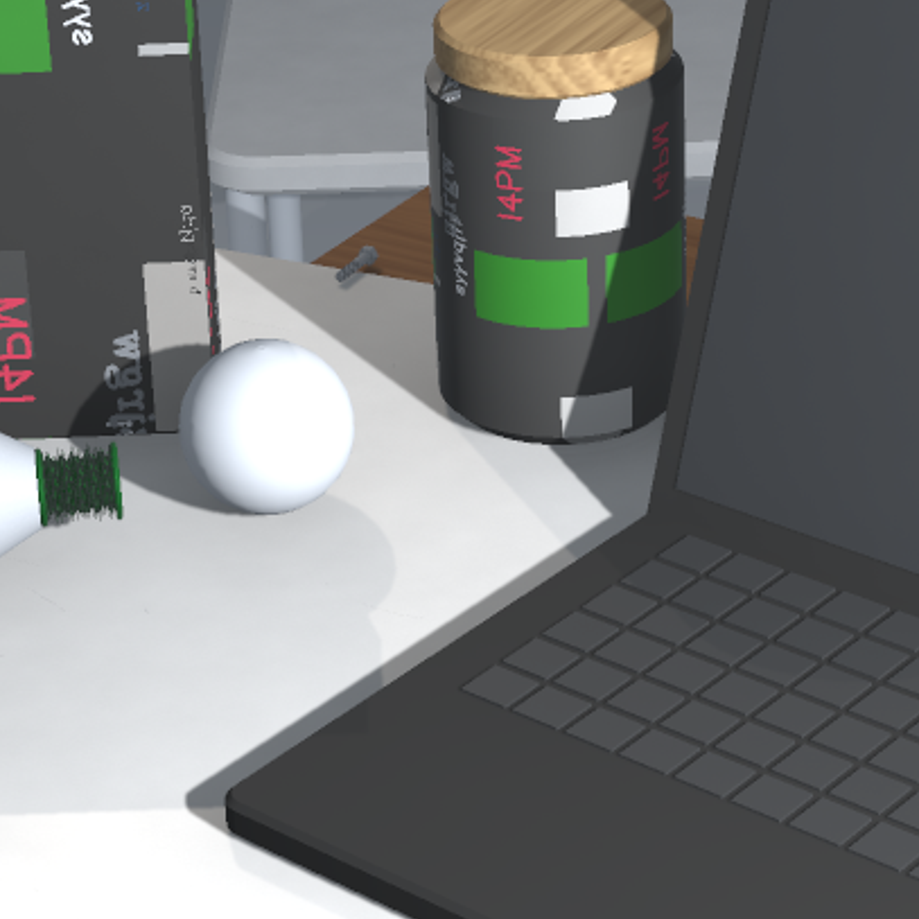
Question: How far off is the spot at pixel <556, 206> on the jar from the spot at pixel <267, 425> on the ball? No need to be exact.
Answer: About 12 centimeters

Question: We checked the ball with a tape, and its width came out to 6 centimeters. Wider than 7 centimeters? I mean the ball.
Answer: No

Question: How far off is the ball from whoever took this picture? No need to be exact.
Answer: About 125 centimeters

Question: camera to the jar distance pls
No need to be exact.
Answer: About 127 centimeters

